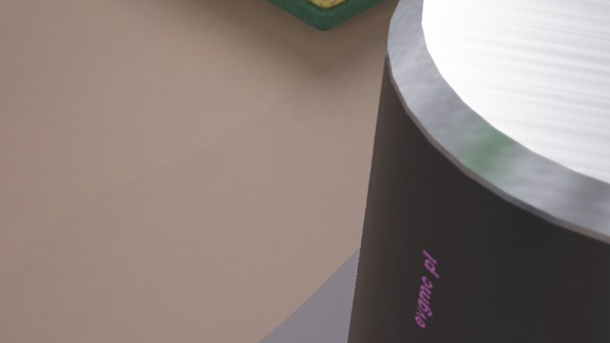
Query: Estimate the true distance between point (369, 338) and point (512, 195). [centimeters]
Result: 5
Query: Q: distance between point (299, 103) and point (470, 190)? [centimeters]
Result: 19
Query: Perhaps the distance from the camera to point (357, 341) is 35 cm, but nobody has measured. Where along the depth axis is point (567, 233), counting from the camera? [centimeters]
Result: 18
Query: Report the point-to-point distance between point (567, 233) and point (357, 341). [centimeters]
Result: 6
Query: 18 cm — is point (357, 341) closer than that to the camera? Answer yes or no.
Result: No
